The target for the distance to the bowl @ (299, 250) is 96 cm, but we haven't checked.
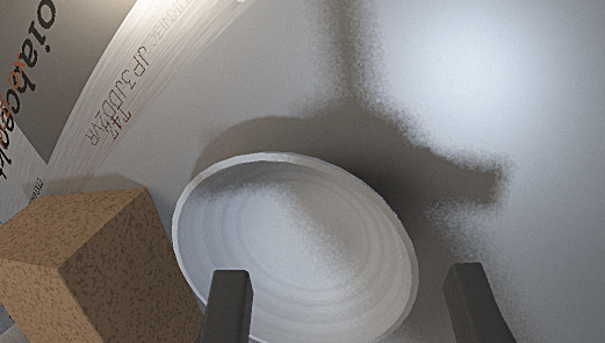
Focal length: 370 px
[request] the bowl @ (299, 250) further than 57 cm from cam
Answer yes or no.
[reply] no
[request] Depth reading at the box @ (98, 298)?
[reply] approximately 15.4 cm
